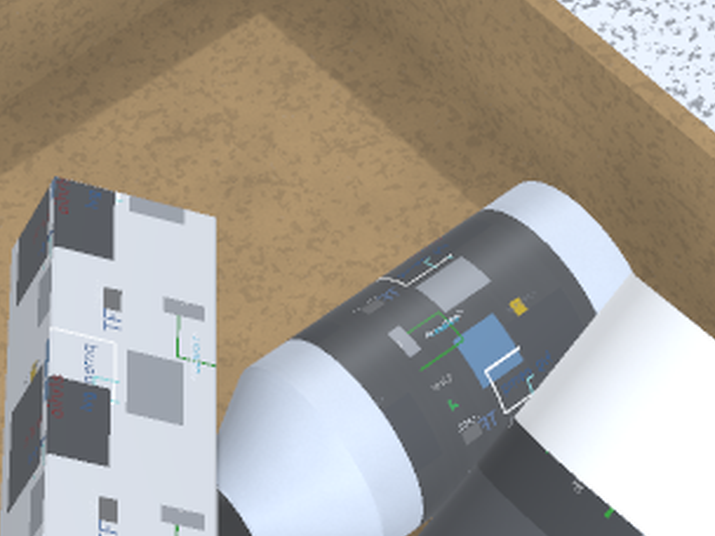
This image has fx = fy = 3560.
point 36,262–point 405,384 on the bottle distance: 100 mm
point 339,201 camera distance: 1029 mm
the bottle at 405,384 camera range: 916 mm
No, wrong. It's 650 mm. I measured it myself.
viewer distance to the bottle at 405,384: 650 mm
